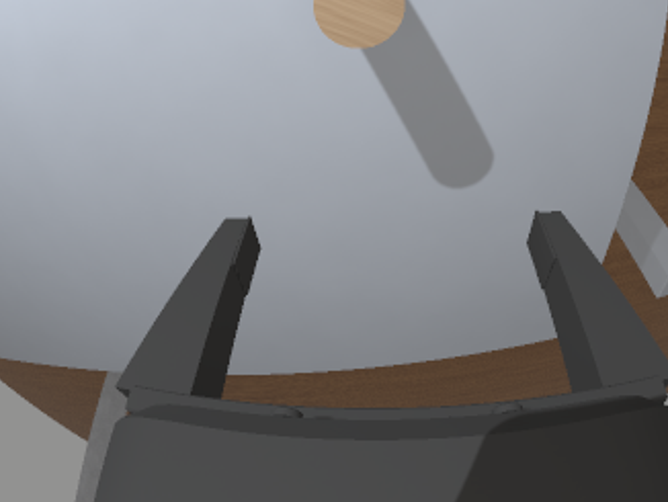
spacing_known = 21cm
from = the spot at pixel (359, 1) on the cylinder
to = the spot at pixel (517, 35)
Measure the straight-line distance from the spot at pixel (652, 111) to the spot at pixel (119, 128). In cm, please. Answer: Straight line: 234.8cm.
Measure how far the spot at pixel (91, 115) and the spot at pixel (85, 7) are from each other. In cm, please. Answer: Straight line: 13.6cm.
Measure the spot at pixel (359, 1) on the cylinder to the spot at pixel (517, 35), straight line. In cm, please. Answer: It comes to 21cm.
